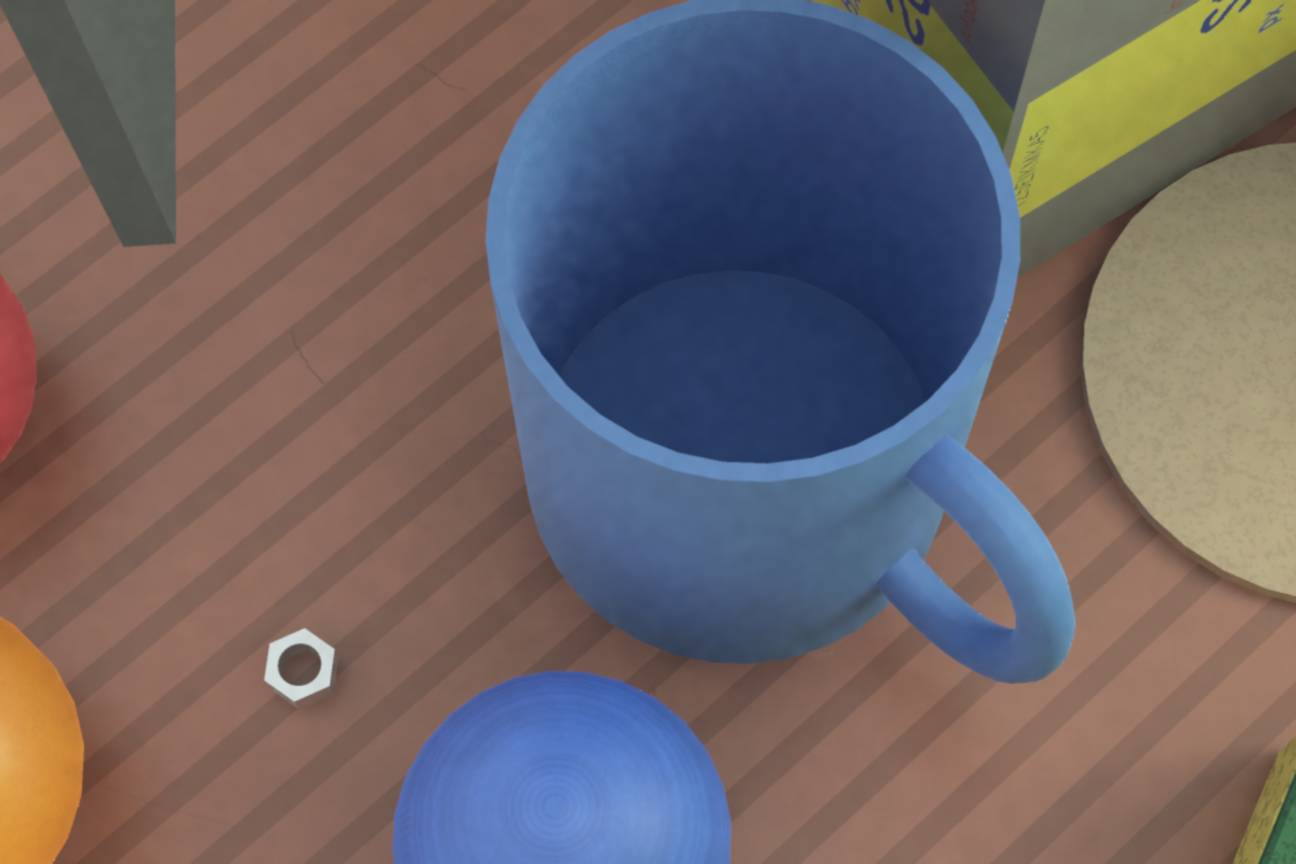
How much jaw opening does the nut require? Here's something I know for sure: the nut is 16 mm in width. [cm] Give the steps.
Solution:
Real size ≈ 1.6 cm (your figure)
There's nothing to calculate: the width is 1.6 cm.
